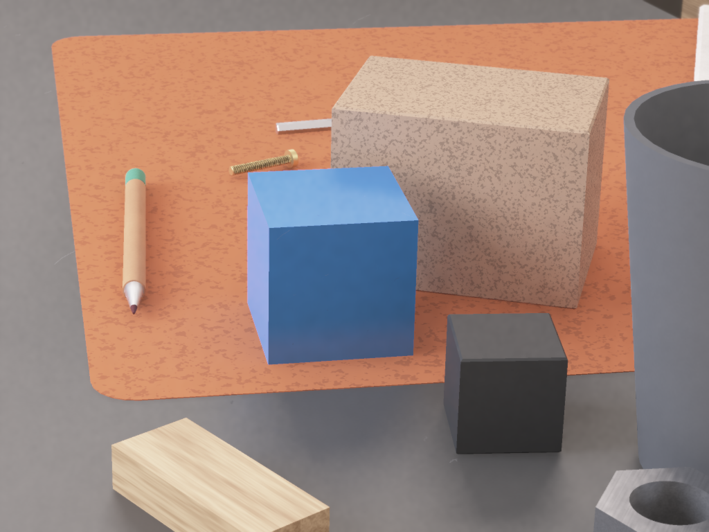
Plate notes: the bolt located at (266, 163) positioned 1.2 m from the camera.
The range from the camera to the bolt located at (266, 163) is 1.2 m.
